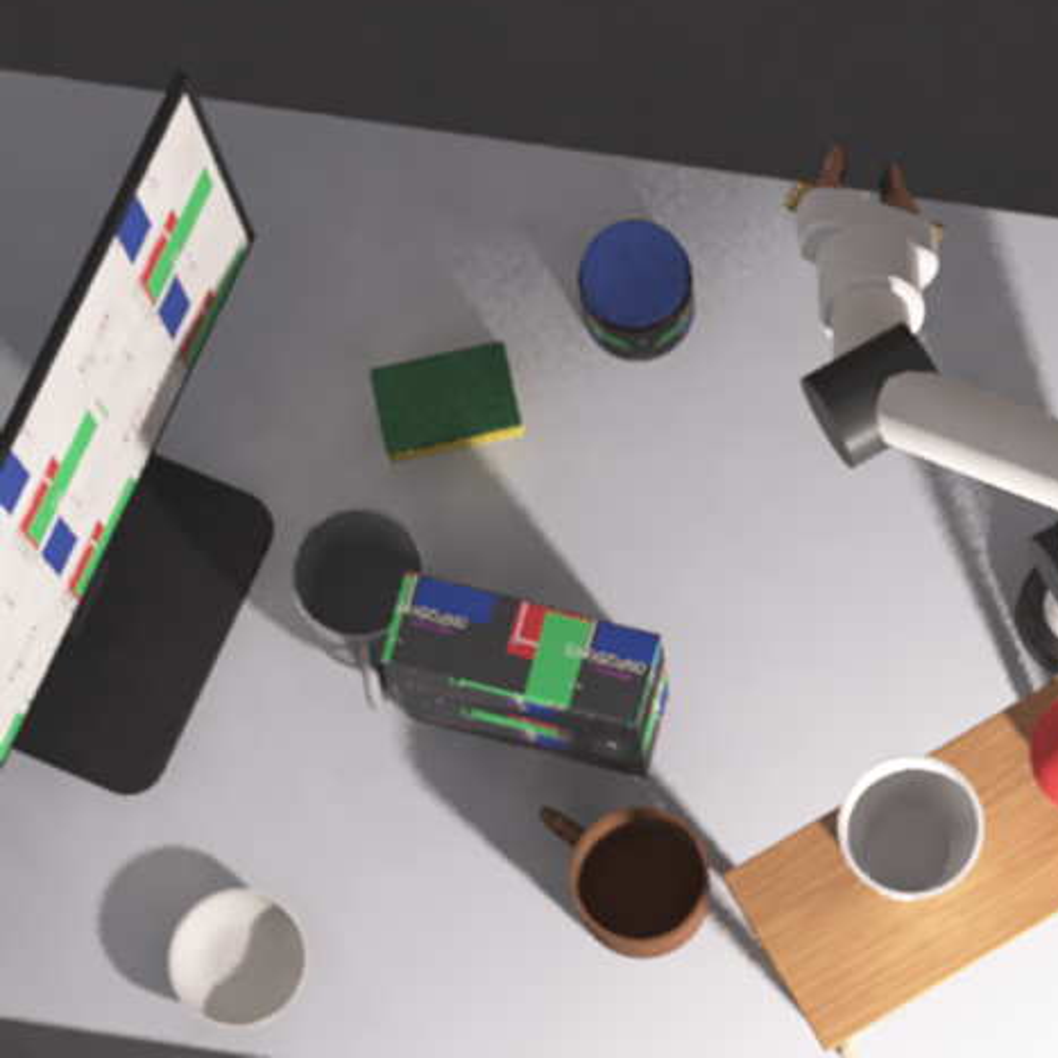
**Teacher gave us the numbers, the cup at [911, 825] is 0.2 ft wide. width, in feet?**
0.2 ft

